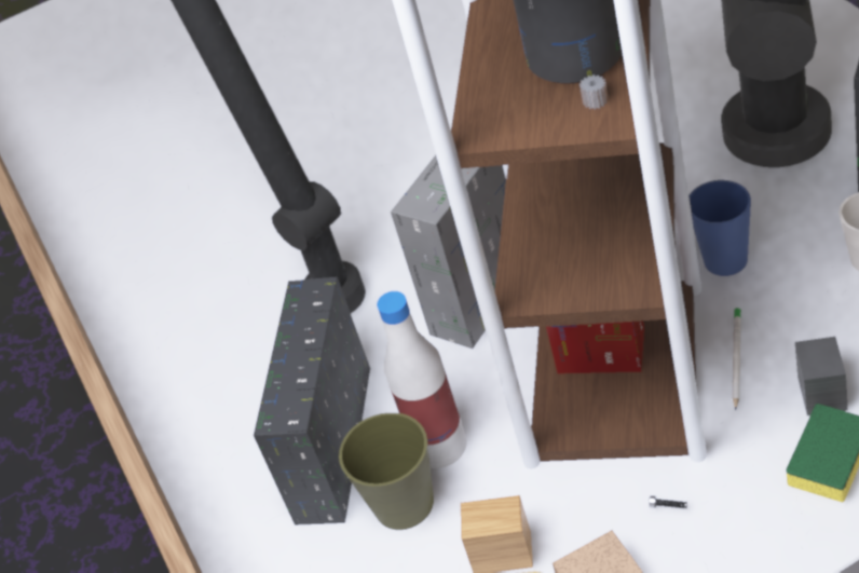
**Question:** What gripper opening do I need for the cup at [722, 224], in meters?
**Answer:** 0.06m

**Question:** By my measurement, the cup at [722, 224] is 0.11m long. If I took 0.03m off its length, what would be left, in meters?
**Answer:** 0.08m

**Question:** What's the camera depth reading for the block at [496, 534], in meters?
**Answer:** 1.49m

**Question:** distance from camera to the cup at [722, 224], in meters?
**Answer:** 1.69m

